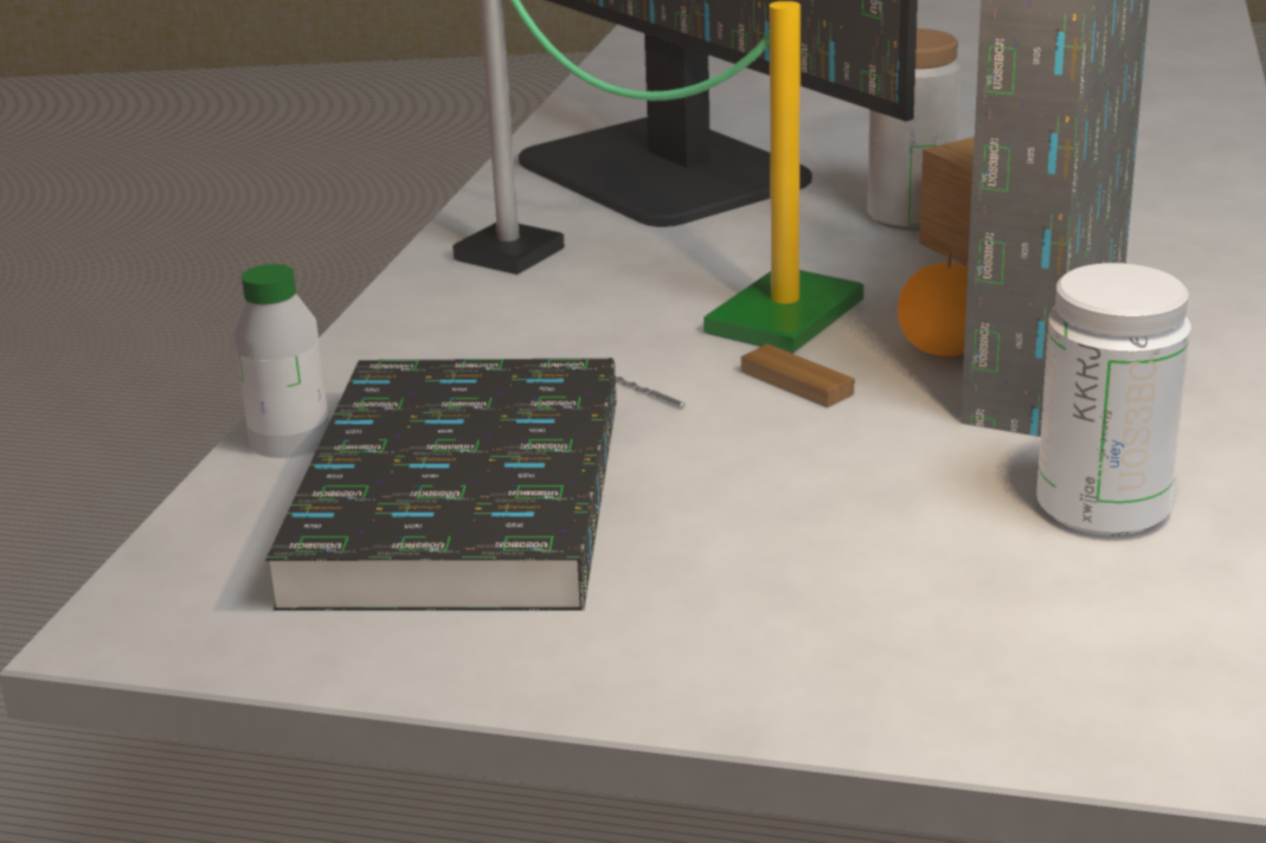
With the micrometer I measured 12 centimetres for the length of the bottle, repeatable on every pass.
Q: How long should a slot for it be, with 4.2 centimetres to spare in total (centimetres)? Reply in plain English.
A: That comes to 16.2 centimetres.
